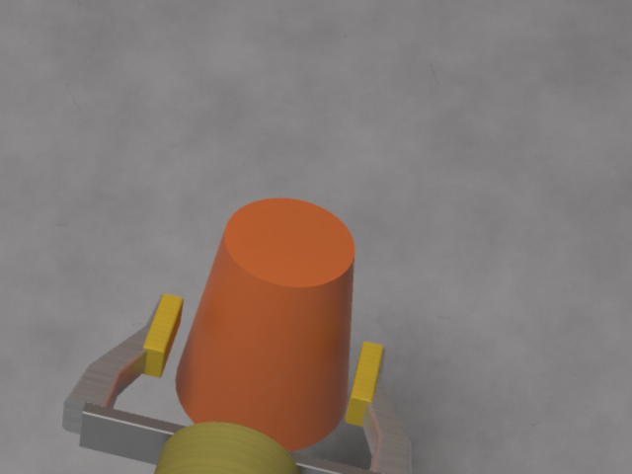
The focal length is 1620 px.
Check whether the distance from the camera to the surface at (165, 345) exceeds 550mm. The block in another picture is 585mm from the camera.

yes

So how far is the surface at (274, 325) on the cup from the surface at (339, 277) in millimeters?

34mm

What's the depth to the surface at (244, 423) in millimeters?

707mm

